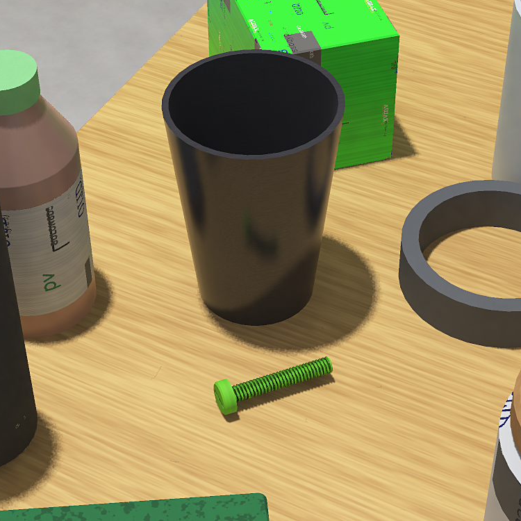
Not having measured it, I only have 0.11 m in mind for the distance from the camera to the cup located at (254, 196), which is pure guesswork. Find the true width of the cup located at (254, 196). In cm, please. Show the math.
Depth ≈ 60.9 cm
Opposite edges: (175, 173), (327, 199)
Size in the image = sqrt((327 - 175)^2 + (199 - 173)^2) = 154 px
Focal length ≈ 1380 px
Physical size = depth * size in the image / focal length = 60.9 * 154 / 1380 = 6.8 cm
